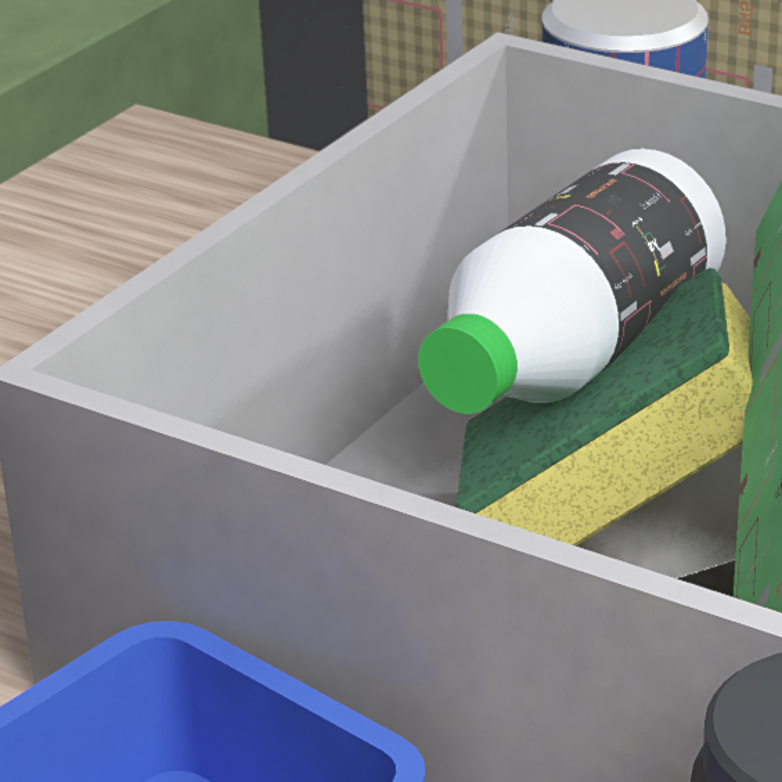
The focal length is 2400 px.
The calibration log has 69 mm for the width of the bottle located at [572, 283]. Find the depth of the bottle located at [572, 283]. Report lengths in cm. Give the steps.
Physical size = 6.9 cm, as given
Endpoints: (517, 220), (618, 355)
Size in the image = √((618 - 517)² + (355 - 220)²) = 169 px
Distance = focal length · physical size / size in the image = 2400 · 6.9 / 169 = 98.0 cm
